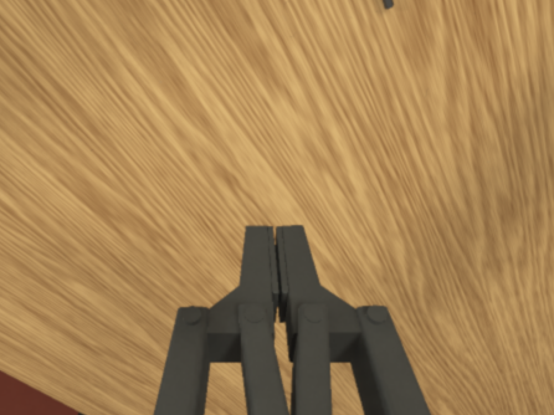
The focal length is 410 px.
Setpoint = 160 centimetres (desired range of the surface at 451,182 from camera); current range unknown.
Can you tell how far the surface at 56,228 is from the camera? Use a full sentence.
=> The range from the camera to the surface at 56,228 is 52 centimetres.
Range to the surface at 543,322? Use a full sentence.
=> The camera is separated from the surface at 543,322 by 67 centimetres.
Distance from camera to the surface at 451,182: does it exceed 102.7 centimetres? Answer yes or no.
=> No.
